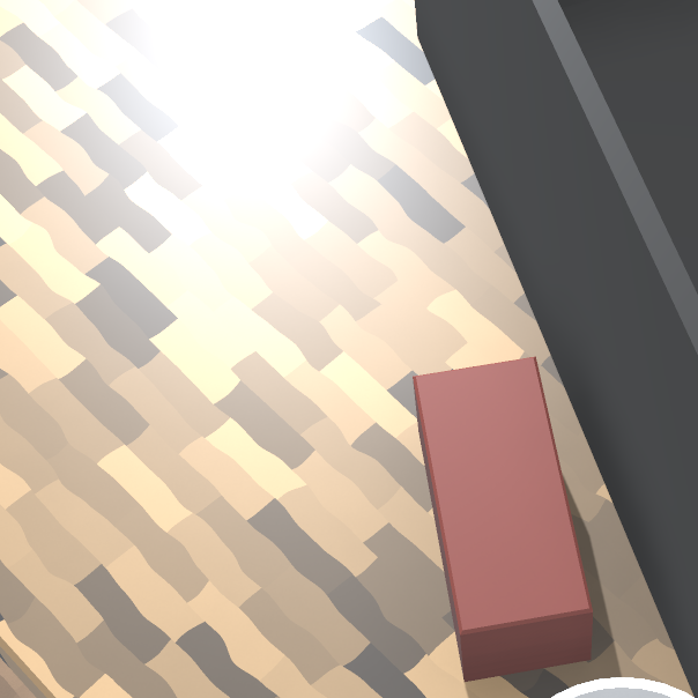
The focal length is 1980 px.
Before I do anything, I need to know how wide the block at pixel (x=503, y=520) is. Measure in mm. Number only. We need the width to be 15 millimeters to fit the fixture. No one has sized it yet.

44

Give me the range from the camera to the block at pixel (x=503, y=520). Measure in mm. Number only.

642

